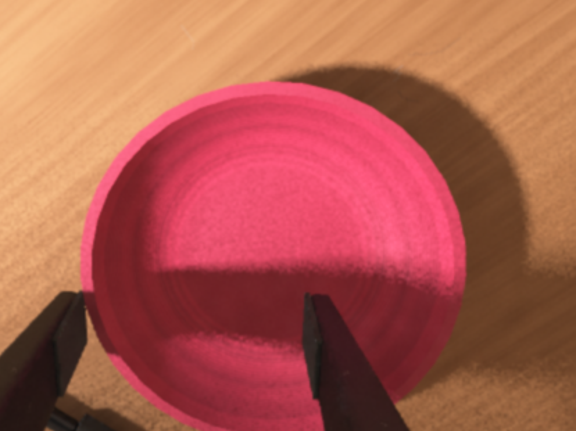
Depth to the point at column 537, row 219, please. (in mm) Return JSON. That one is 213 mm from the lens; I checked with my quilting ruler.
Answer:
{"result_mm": 213}
